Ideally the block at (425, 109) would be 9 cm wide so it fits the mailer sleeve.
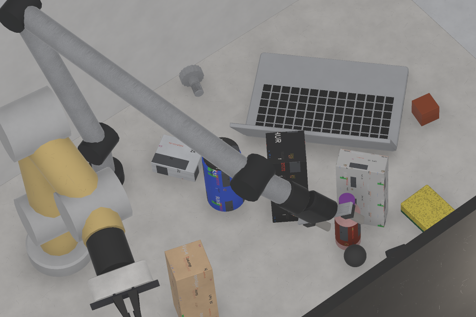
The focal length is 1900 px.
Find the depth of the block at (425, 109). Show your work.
Real size ≈ 5.1 cm
Endpoints: (413, 114), (437, 104)
Size in pixels = √((437 - 413)² + (114 - 104)²) = 26 px
Distance = focal length × real size / size in pixels = 1900 × 5.1 / 26 = 372.7 cm
